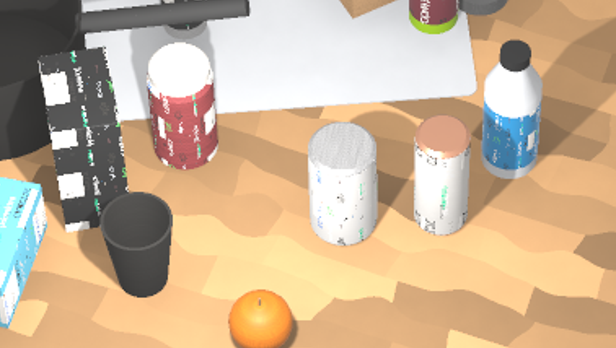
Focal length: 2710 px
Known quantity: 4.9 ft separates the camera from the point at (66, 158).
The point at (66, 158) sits 4.9 ft from the camera.
